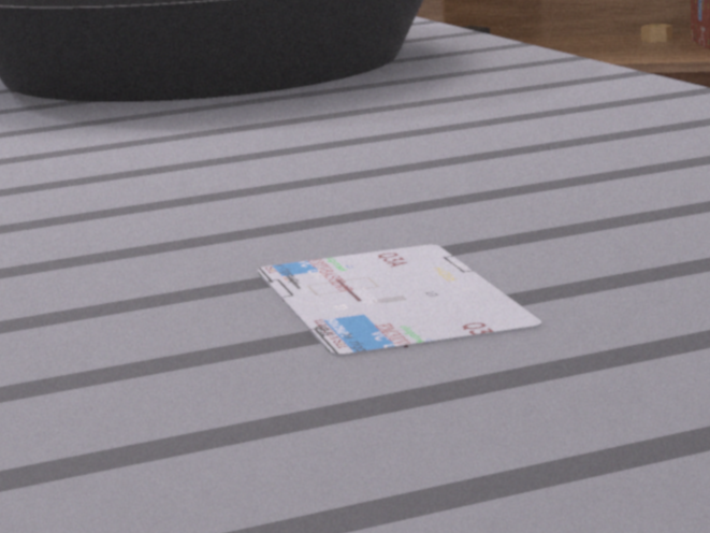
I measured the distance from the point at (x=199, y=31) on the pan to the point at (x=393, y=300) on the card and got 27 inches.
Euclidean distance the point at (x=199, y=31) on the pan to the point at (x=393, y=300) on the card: 27 inches
